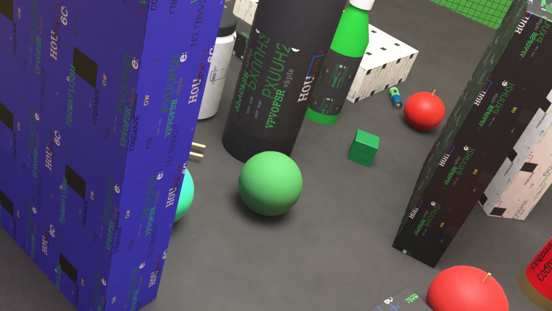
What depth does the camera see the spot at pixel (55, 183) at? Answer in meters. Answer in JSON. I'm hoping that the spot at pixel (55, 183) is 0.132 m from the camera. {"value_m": 0.367}
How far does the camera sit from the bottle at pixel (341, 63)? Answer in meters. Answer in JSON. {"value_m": 0.696}
